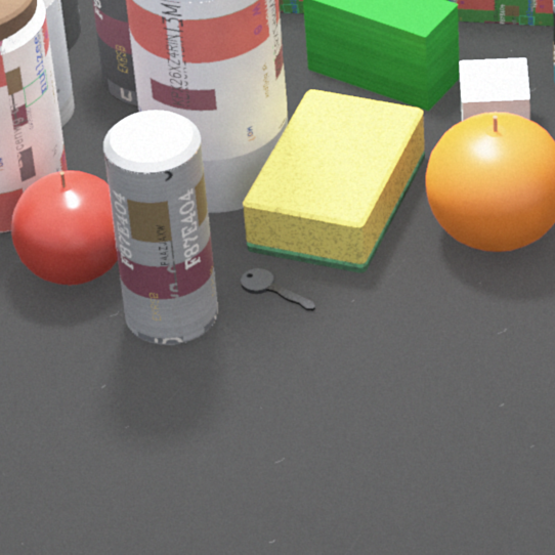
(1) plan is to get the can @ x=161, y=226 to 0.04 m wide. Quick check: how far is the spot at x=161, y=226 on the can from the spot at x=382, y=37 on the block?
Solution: Approx. 0.26 m.
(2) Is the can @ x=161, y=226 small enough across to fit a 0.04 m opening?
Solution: No.
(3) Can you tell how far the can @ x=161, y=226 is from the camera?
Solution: Approx. 1.69 m.
